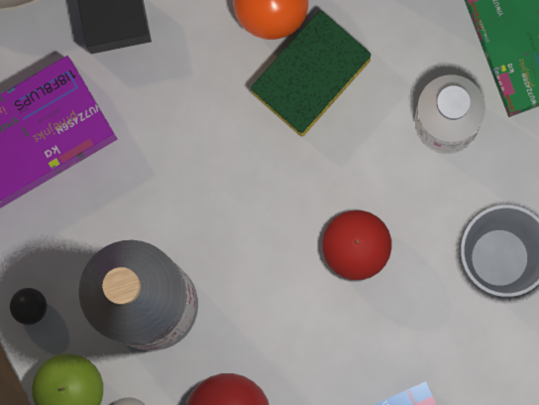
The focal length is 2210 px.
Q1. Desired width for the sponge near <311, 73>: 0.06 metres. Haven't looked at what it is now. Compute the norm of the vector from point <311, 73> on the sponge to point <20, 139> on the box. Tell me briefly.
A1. That's roughly 0.29 metres.

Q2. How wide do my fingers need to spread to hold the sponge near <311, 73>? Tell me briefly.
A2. About 0.07 metres.

